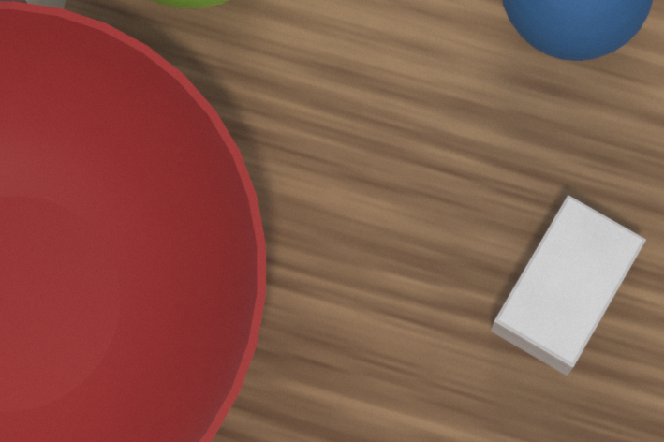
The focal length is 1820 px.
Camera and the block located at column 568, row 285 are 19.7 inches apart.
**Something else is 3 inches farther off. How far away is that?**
22.7 inches.

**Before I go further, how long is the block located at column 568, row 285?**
1.7 inches.

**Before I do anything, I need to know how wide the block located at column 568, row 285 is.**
1 inch.

